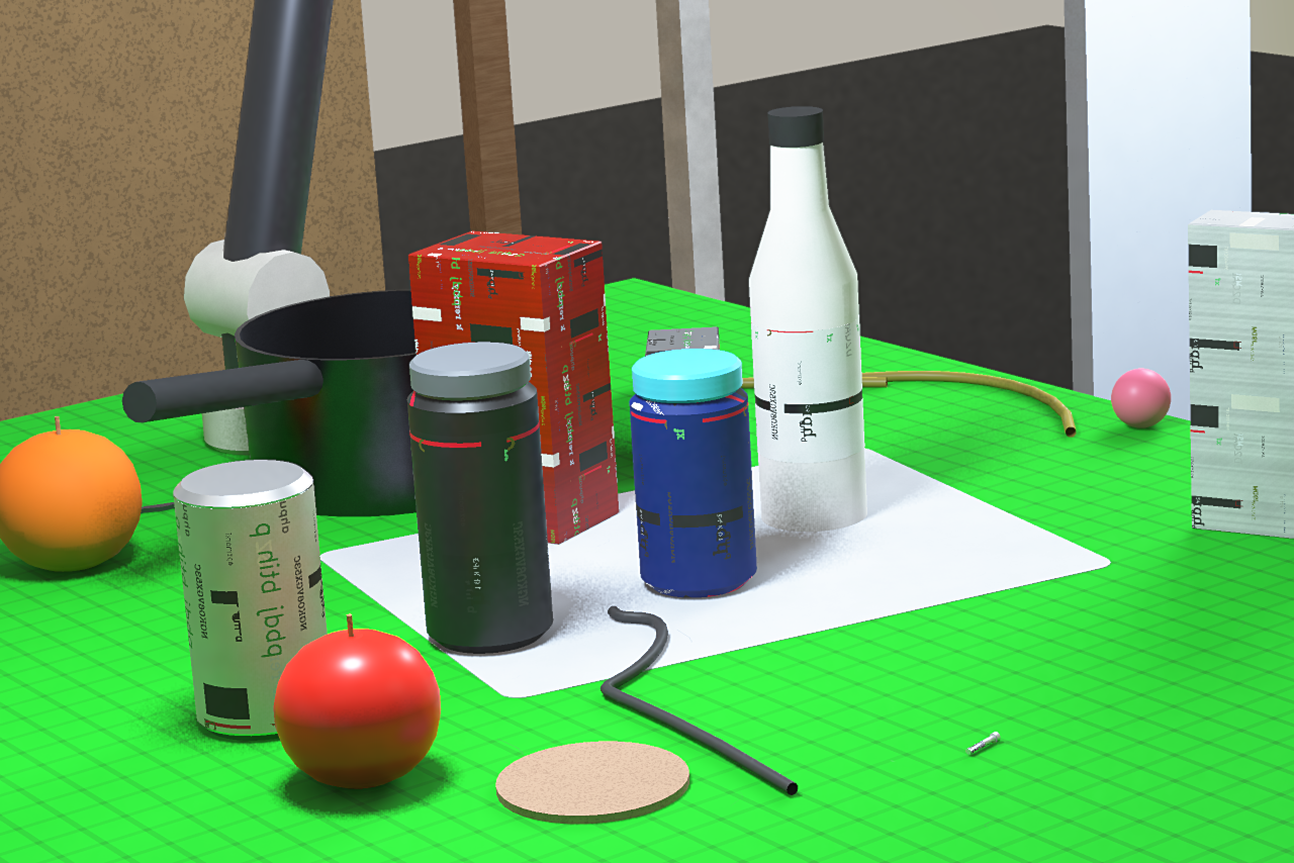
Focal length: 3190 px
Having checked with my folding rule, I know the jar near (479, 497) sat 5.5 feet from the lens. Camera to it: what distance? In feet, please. 5.5 feet.
